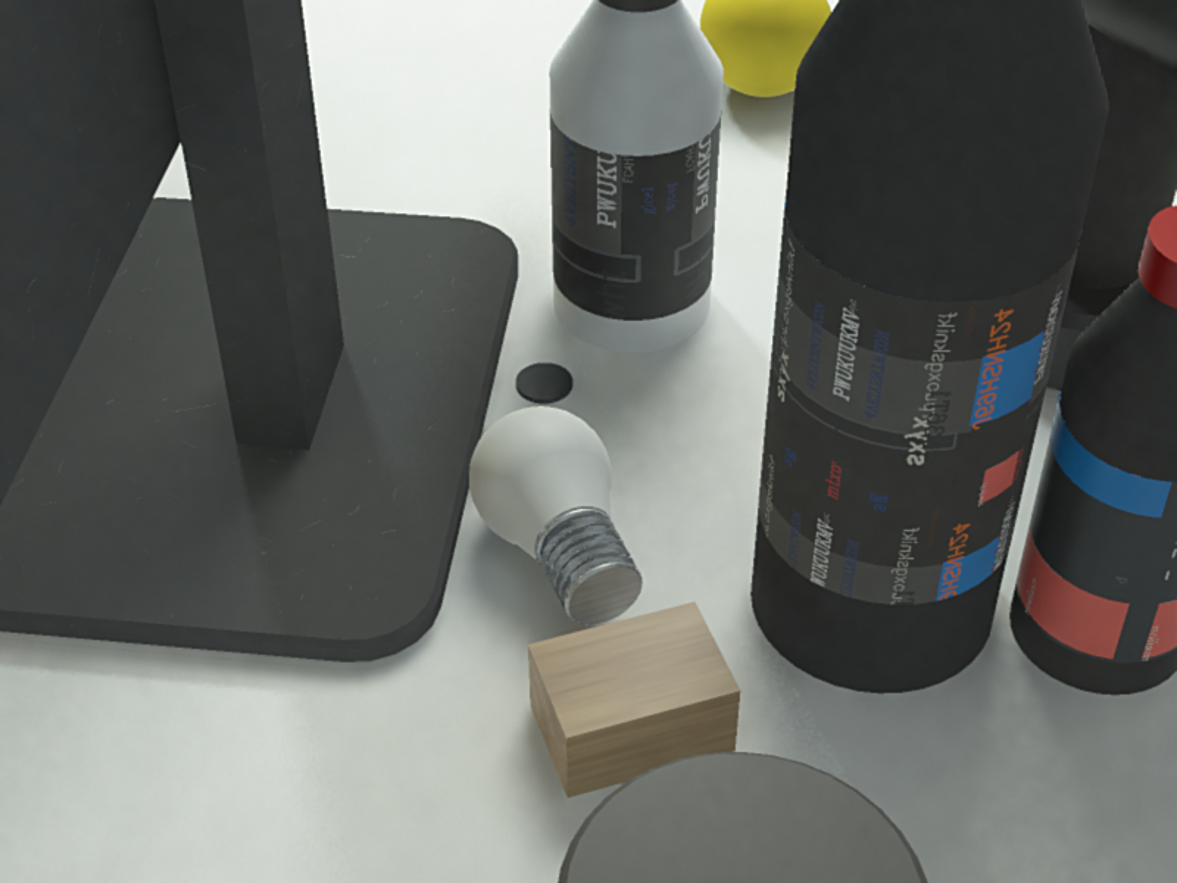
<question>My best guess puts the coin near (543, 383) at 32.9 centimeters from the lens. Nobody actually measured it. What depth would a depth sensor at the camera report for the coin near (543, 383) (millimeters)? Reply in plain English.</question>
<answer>Depth: 644 millimeters.</answer>
